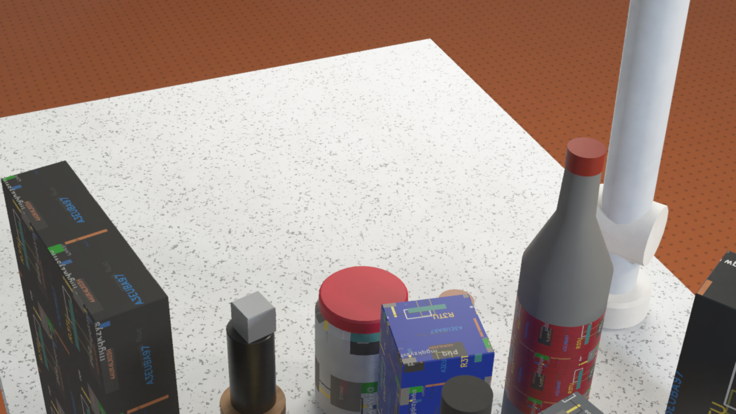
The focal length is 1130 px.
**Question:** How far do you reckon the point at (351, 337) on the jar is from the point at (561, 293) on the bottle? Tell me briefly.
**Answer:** The distance is about 18.7 cm.

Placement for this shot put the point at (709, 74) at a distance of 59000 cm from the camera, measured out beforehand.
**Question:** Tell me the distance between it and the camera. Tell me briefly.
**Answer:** 59000 cm can't be right. It looks like about 336.5 cm.

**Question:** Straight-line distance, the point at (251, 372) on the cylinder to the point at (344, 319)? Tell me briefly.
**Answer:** About 9.3 cm, straight-line.

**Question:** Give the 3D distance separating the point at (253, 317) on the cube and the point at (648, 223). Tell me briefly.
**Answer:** 41.2 cm

